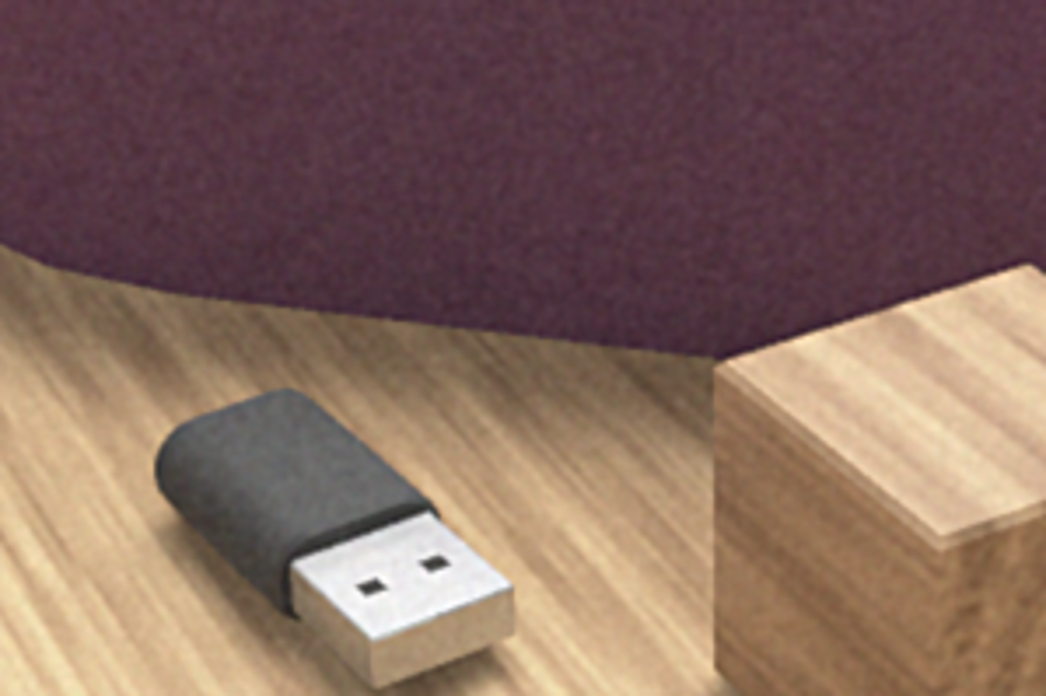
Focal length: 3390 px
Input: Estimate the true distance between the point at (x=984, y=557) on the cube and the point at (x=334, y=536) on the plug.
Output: Approximately 0.055 m
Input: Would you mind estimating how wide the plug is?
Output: Approximately 0.013 m
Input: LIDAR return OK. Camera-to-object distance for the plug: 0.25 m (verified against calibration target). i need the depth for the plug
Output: 0.25 m
